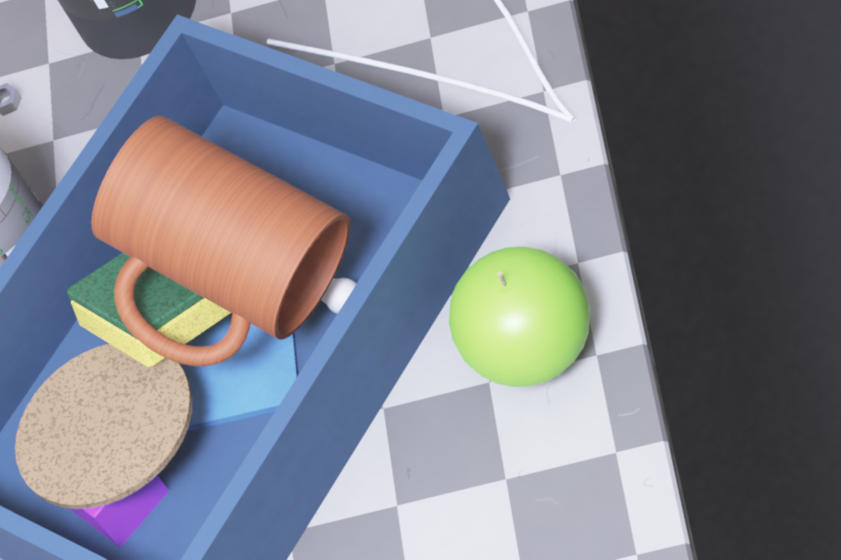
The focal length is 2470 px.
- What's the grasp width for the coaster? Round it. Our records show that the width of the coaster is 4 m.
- About 0.1 m, going by the photo. Is 4 m a typo?
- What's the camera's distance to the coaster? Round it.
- 1.3 m
